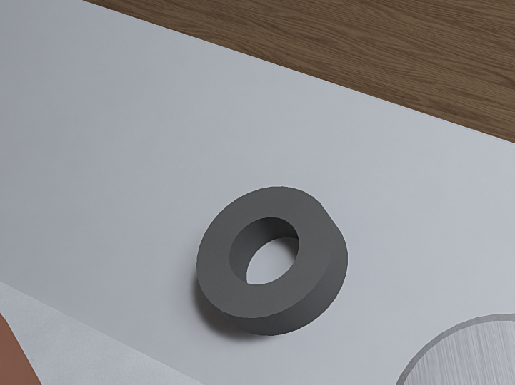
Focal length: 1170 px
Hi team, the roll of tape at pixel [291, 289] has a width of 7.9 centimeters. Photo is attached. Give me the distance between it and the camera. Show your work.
Physical span ≈ 7.9 cm, as given
Edges: (218, 309), (327, 212)
Span in pixels = √((327 - 218)² + (309 - 212)²) = 146 px
Depth = focal length × physical span / span in pixels = 1170 × 7.9 / 146 = 63.3 cm
